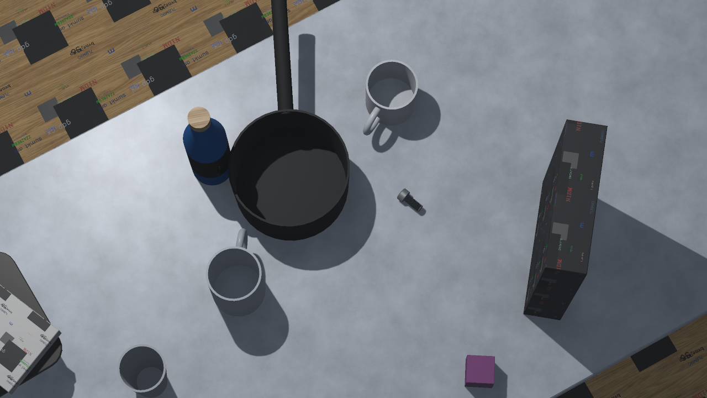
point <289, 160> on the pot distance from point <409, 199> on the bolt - 0.18 meters
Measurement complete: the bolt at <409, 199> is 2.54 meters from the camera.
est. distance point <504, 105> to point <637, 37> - 0.22 meters
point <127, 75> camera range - 3.25 meters
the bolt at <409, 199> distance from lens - 2.54 meters
